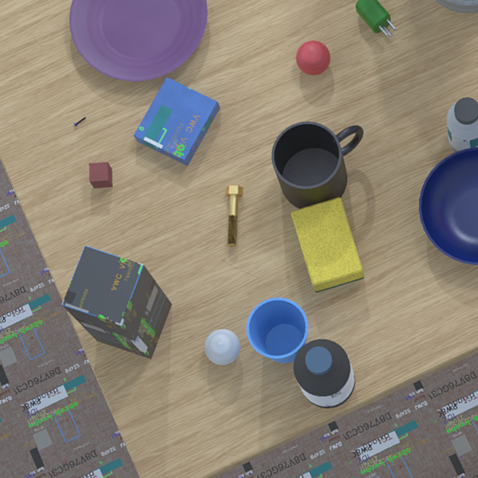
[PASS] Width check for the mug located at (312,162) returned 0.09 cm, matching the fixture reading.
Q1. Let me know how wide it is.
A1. About 0.09 metres, going by the photo. Is 0.09 cm a typo?

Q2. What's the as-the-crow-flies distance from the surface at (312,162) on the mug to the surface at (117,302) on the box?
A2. 0.35 metres.

